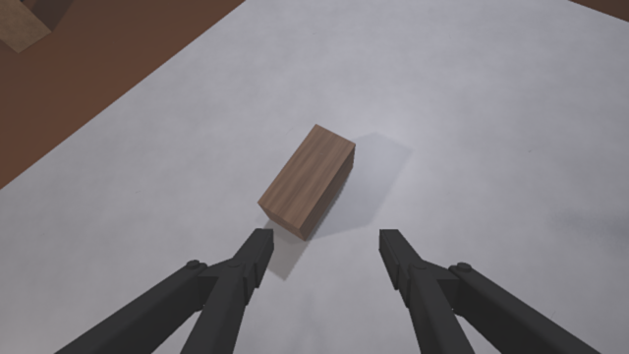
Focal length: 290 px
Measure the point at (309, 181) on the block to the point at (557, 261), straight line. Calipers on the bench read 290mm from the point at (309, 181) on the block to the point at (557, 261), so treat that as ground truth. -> 290mm
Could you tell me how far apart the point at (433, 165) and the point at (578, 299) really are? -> 202mm
